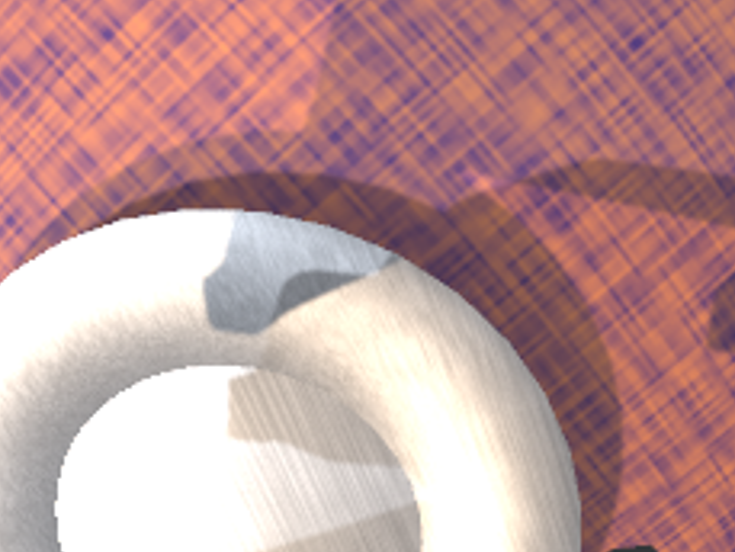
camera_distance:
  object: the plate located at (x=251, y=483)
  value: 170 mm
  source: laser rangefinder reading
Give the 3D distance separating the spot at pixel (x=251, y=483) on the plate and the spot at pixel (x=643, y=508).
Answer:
93 mm.
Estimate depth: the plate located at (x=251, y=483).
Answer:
170 mm.
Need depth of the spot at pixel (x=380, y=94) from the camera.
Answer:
159 mm.
